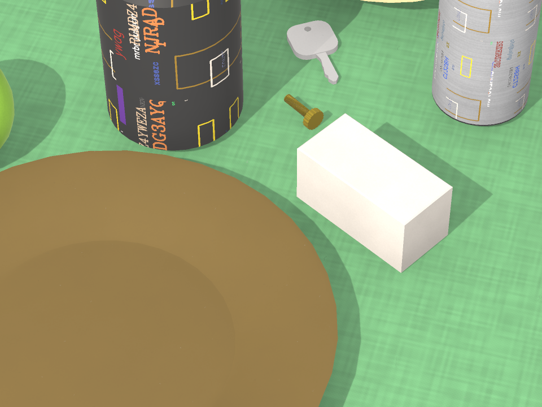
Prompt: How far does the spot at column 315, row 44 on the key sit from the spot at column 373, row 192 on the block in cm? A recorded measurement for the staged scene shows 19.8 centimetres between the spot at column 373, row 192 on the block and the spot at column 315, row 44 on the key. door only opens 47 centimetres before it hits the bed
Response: 19.8 cm

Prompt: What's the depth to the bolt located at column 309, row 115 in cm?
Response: About 124.7 cm

